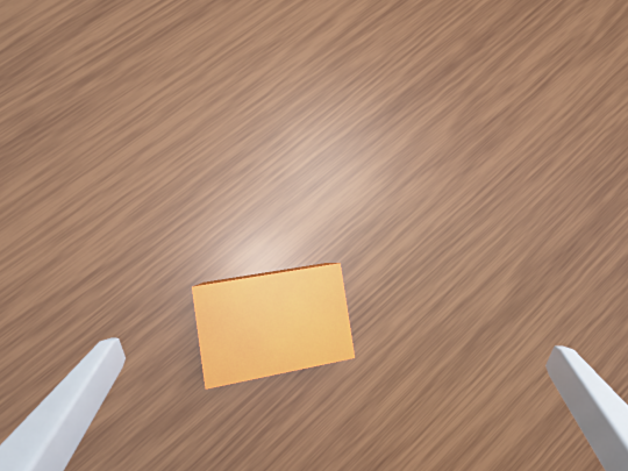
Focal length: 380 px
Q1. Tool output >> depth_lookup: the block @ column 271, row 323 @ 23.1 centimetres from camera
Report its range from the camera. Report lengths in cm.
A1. 23.1

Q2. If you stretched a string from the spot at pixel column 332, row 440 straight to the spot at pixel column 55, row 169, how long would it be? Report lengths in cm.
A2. 26.9

